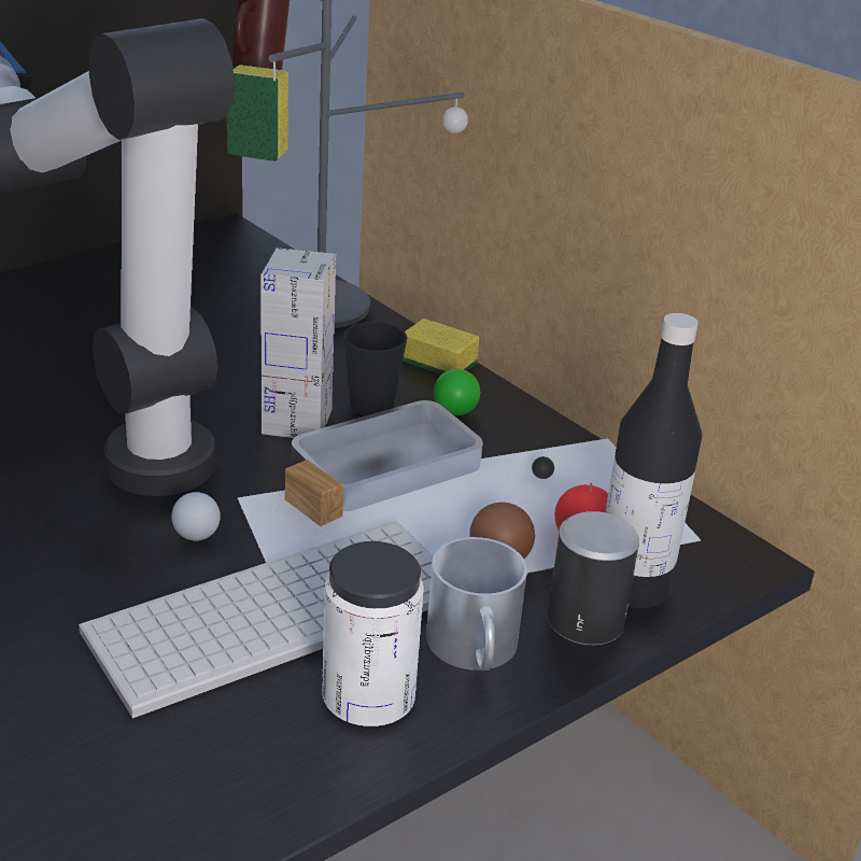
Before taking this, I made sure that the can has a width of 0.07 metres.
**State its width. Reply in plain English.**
The width of the can is 0.07 metres.

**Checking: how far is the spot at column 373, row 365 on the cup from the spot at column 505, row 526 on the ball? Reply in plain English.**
As the crow flies, the spot at column 373, row 365 on the cup to the spot at column 505, row 526 on the ball is 0.31 metres.

